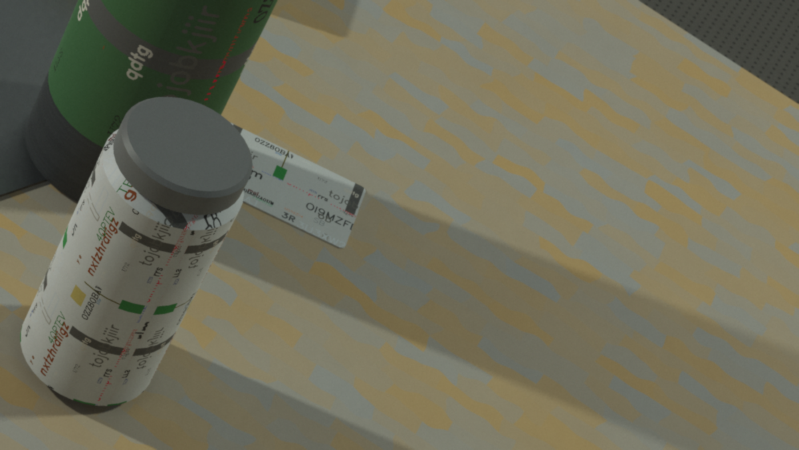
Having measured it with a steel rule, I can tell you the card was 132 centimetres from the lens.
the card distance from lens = 132 centimetres
